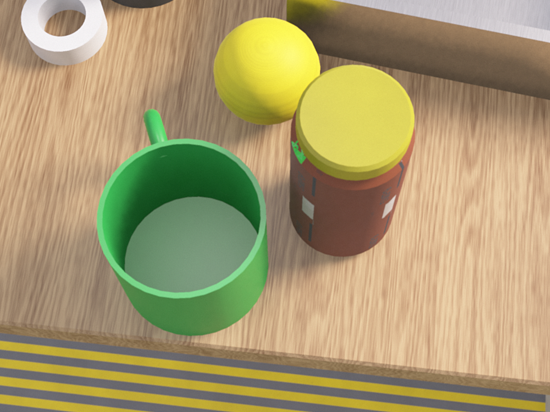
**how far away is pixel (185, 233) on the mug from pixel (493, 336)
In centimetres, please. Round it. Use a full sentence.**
From pixel (185, 233) on the mug to pixel (493, 336) it is 20 centimetres.

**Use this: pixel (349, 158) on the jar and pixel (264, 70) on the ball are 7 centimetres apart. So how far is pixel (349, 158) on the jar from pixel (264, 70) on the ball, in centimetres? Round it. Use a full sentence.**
Measured point to point, pixel (349, 158) on the jar and pixel (264, 70) on the ball are 7 centimetres apart.

